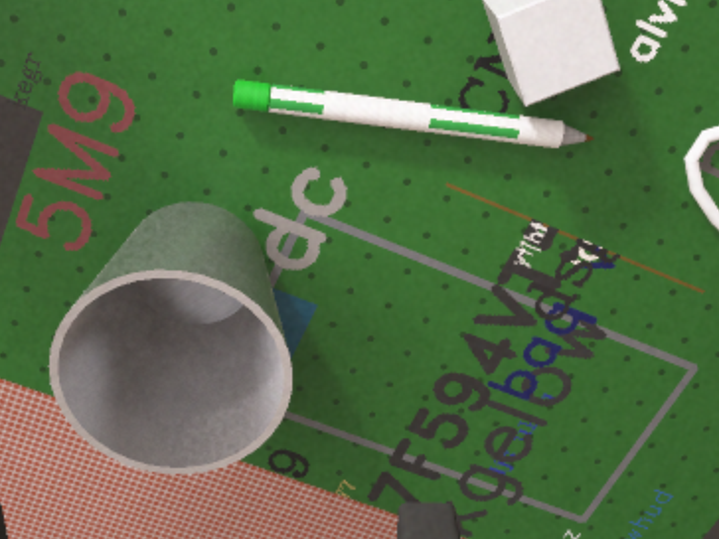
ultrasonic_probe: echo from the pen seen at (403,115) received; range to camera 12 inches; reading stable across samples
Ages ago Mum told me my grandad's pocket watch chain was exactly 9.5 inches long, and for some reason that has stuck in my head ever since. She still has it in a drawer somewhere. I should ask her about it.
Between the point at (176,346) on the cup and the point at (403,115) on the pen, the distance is 4.2 inches.
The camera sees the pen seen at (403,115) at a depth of 12 inches.
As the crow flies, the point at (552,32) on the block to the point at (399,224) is 3.3 inches.
